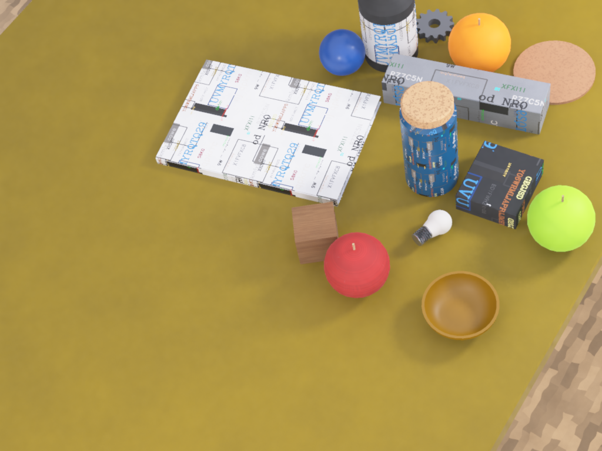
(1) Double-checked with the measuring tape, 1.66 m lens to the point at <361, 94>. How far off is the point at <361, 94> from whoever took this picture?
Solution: 1.66 m
